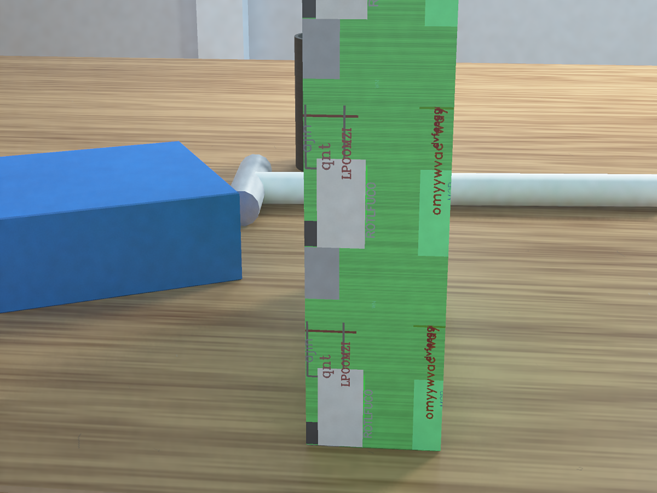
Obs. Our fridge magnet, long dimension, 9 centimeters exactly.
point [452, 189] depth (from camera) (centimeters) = 76.7
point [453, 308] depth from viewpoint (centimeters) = 58.9
